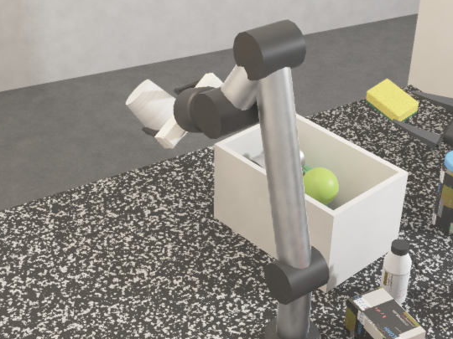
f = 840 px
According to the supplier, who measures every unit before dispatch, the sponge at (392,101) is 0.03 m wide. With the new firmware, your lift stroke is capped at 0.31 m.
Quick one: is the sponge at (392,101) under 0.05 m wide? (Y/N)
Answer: Y
